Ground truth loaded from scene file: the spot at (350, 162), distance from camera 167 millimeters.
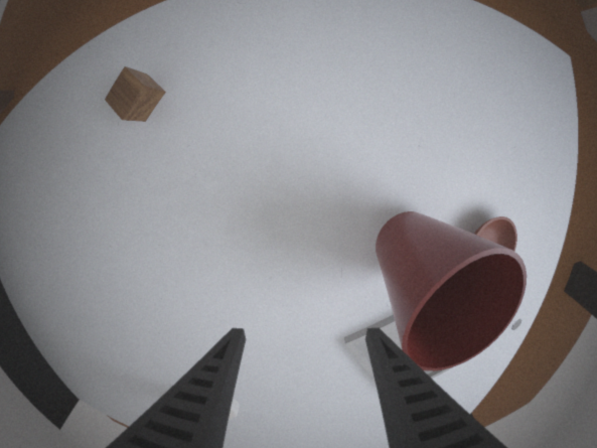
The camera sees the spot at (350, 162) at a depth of 167 millimeters.
